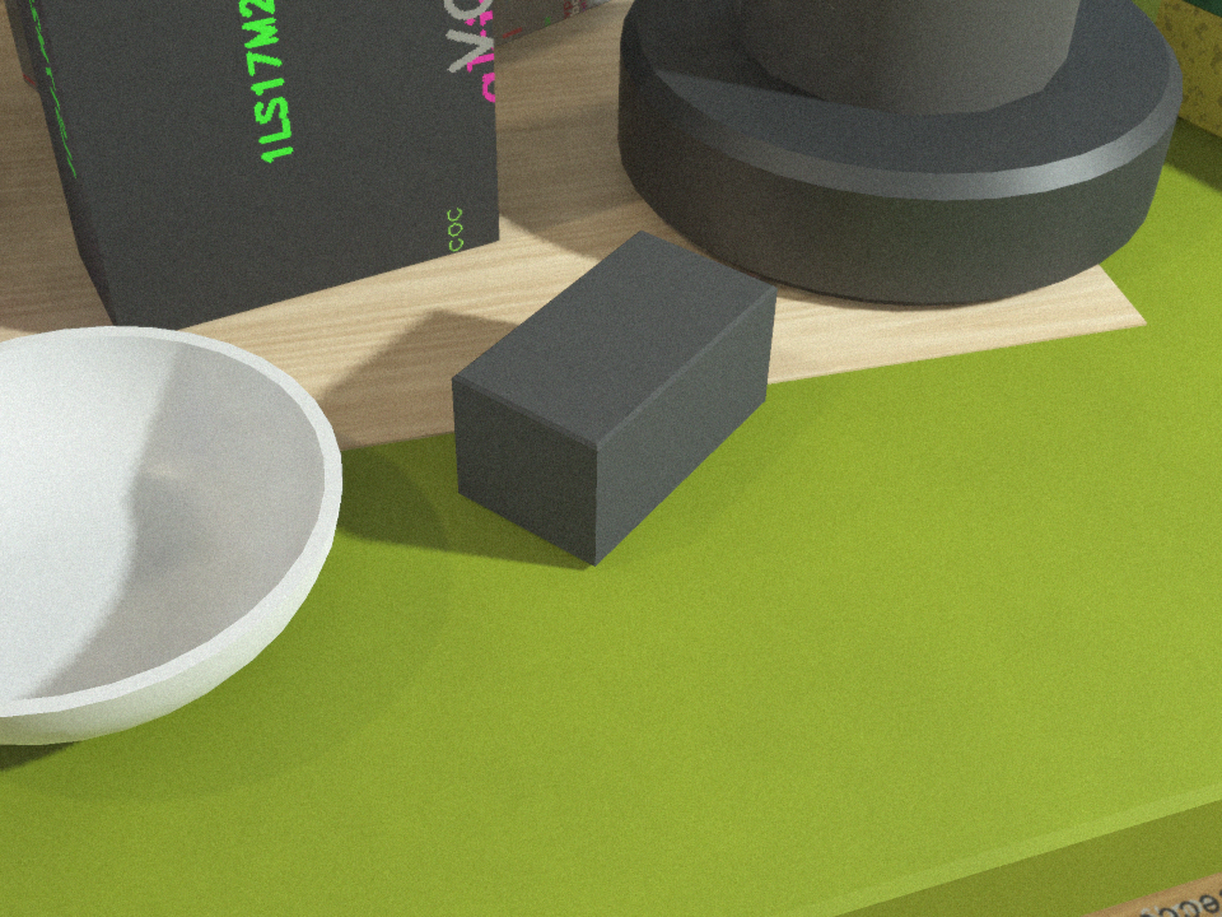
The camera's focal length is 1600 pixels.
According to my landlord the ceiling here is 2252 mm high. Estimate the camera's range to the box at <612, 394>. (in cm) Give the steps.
Real size ≈ 6.8 cm
Opposite edges: (487, 507), (732, 269)
Size in pixels = √((732 − 487)² + (507 − 269)²) = 342 px
Depth = focal length × real size / size in pixels = 1600 × 6.8 / 342 = 31.8 cm
